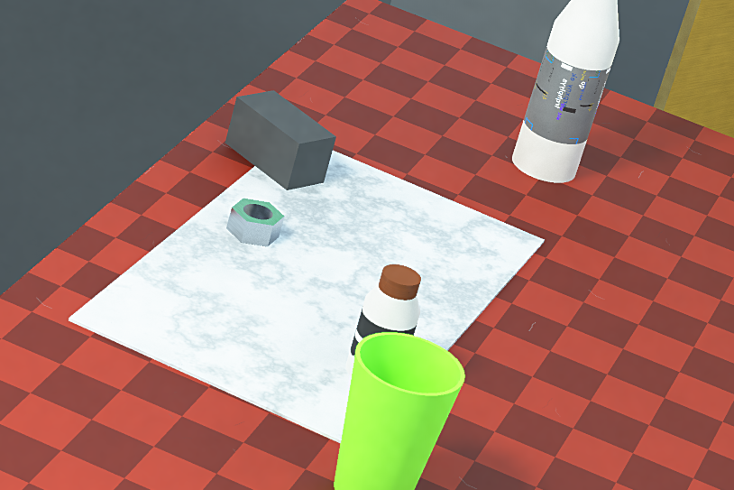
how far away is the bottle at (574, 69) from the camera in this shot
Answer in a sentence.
The camera sees the bottle at (574, 69) at a depth of 2.31 m.

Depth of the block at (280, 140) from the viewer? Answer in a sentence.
The distance from the camera to the block at (280, 140) is 2.22 m.

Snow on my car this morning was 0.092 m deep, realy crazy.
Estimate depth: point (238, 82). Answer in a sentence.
Relative to the camera, point (238, 82) sits at a depth of 3.87 m.

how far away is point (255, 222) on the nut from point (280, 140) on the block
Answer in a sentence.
A string stretched from point (280, 140) on the block to point (255, 222) on the nut would measure 0.12 m.

